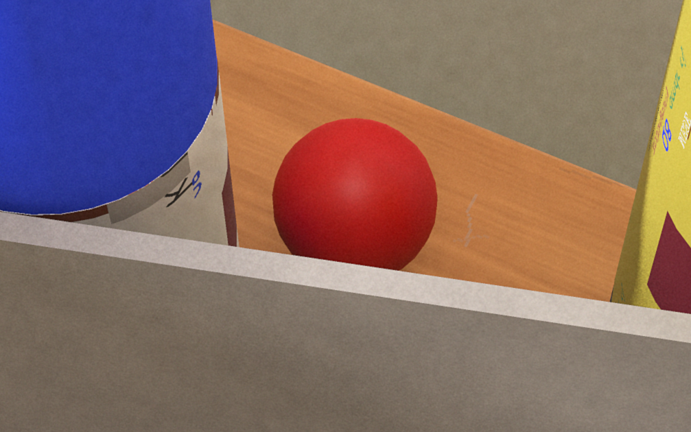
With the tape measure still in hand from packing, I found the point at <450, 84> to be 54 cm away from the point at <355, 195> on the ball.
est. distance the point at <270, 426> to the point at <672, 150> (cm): 9.8
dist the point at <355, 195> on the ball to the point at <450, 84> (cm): 54
